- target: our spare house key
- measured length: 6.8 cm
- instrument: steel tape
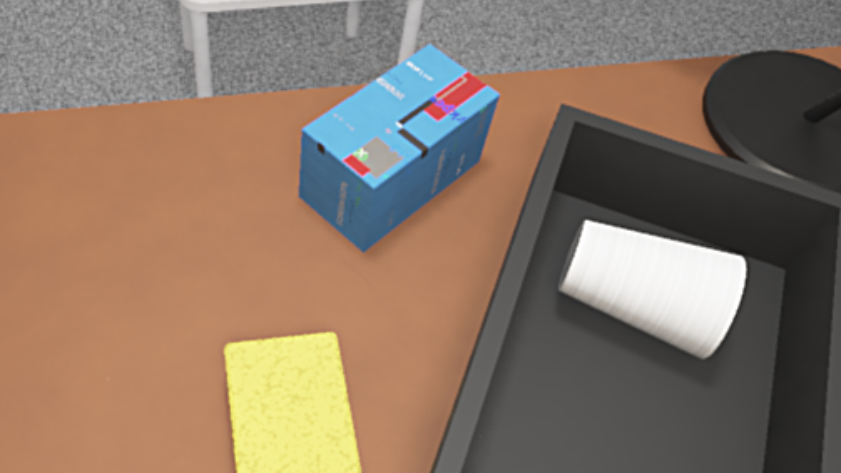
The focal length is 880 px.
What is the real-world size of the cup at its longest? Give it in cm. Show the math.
Distance ≈ 53.5 cm
Opposite edges: (571, 247), (732, 312)
Span in pixels = sqrt((732 - 571)^2 + (312 - 247)^2) = 174 px
Physical span = distance * span in pixels / focal length = 53.5 * 174 / 880 = 10.6 cm
